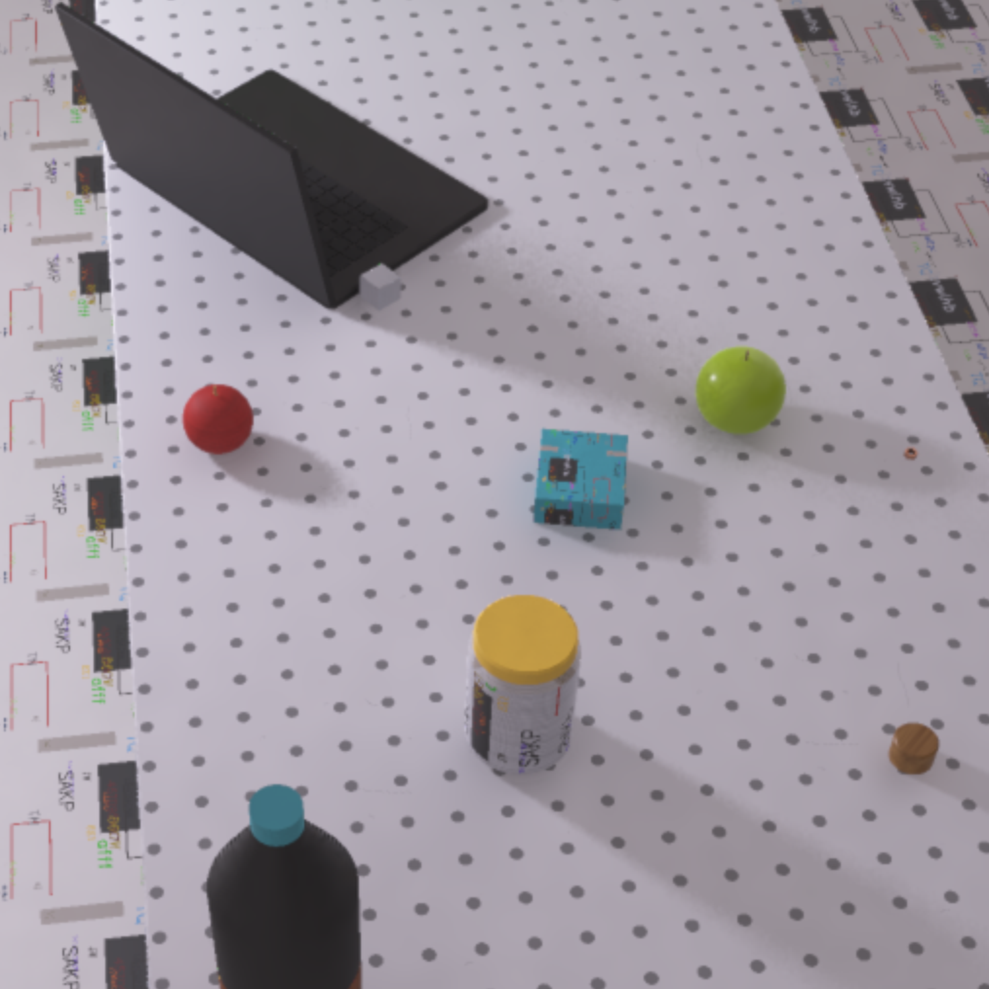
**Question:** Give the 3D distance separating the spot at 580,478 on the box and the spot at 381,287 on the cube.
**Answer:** 29.8 cm.

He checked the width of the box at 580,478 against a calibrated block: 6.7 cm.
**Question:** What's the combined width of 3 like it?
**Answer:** 20.1 cm.

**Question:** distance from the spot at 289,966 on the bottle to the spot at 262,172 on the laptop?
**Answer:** 76.8 cm.

